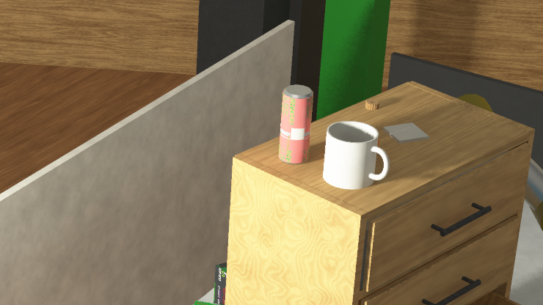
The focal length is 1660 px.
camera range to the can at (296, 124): 2.9 m
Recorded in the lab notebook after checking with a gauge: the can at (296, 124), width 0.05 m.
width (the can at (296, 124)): 0.05 m
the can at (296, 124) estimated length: 0.14 m
